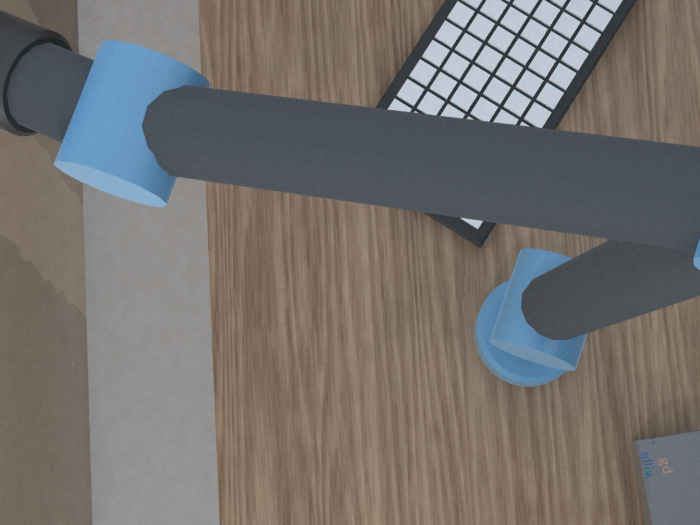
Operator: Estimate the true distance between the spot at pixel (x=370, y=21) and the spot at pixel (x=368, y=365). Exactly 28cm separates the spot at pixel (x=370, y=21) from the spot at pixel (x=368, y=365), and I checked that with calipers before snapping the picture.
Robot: 28cm
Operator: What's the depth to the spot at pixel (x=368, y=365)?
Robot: 137.2cm
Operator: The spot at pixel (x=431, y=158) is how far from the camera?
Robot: 83.9cm
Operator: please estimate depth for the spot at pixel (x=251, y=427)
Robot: 136.3cm
